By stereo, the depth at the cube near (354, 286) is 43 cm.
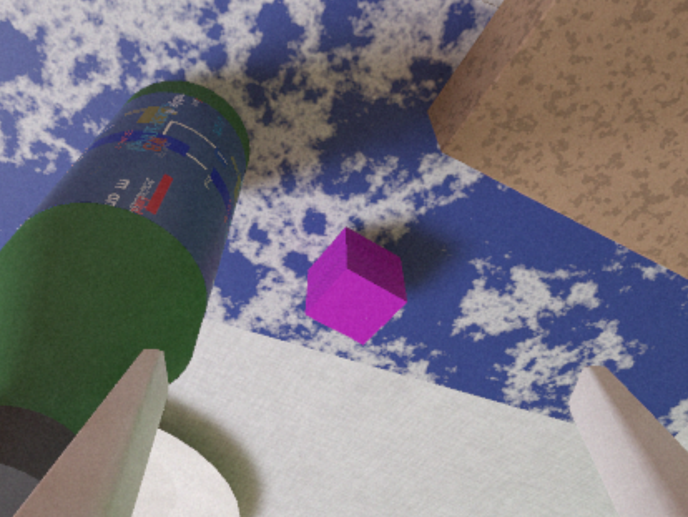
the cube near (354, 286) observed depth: 43 cm
